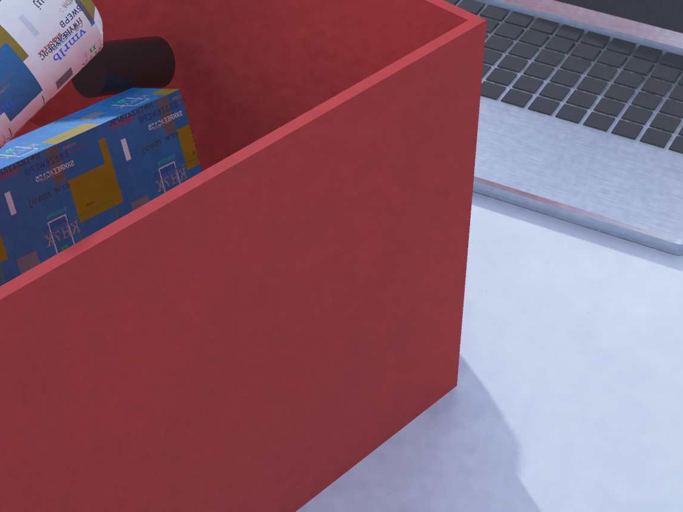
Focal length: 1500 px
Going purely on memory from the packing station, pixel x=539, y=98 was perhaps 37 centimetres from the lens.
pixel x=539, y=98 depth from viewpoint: 98 centimetres
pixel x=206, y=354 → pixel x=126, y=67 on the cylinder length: 21 centimetres
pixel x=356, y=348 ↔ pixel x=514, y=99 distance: 34 centimetres
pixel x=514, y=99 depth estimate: 98 centimetres
